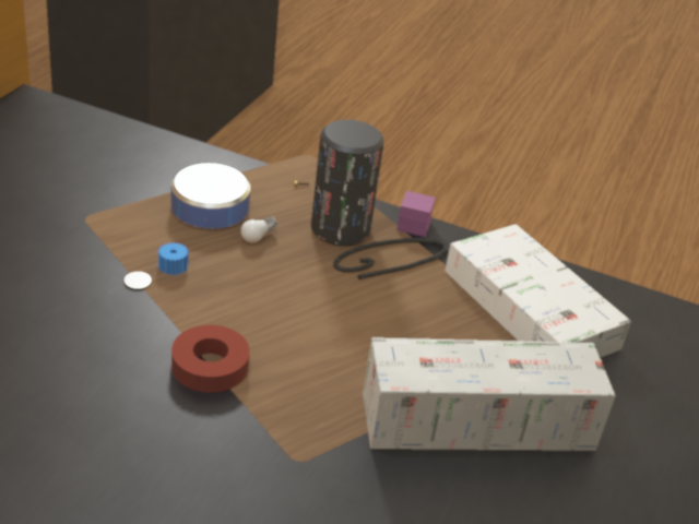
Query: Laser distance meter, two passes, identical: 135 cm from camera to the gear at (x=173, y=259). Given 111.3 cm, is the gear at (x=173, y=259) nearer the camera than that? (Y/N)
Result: N
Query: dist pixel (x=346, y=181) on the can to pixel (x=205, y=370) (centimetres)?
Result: 34.1 cm
